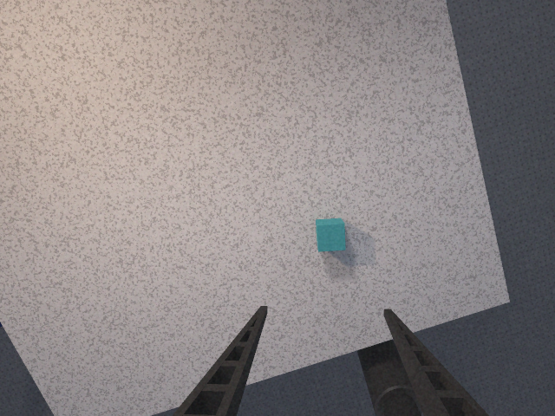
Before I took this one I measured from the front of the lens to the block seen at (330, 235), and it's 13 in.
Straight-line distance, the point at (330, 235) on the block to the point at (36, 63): 16 in.
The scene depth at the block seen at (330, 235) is 13 in.
